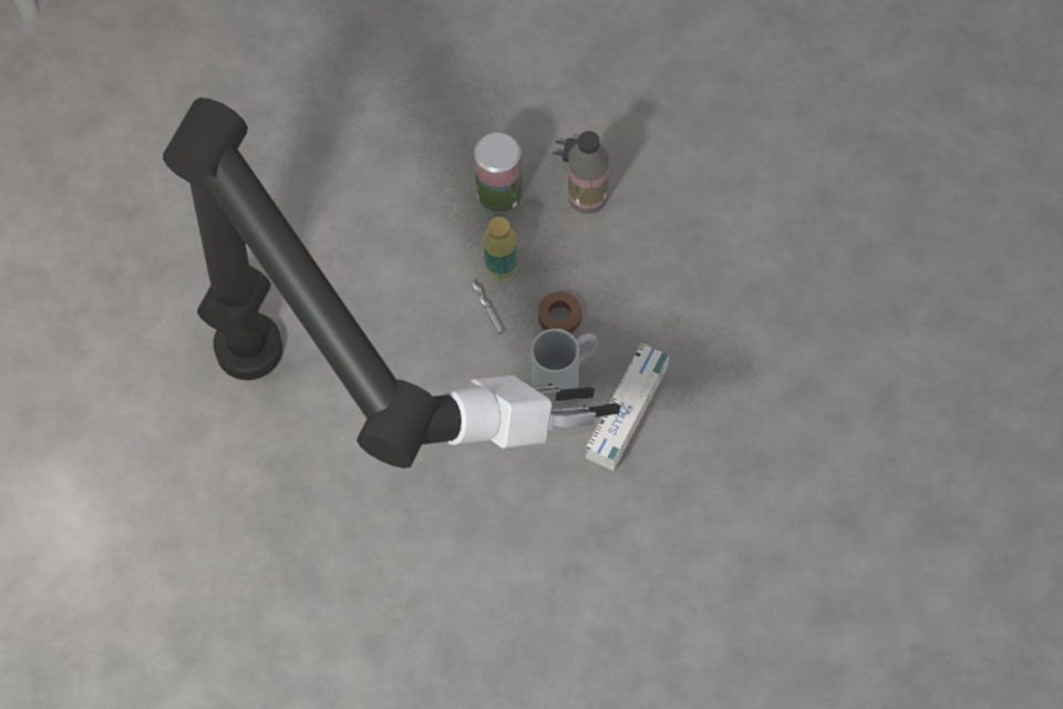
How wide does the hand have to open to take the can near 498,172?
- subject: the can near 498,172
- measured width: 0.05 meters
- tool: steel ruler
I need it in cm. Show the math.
Physical size = 5.0 cm (given)
No estimate is needed, so the answer is 5.0 cm.
